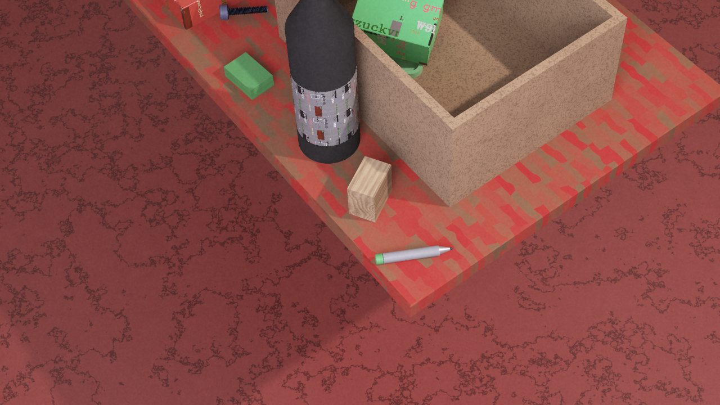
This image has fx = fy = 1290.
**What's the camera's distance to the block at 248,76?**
about 6.1 ft

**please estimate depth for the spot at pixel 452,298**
about 7.9 ft

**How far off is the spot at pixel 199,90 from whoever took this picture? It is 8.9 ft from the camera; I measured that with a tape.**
8.9 ft

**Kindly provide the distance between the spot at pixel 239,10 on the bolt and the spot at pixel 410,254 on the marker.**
about 1.7 ft

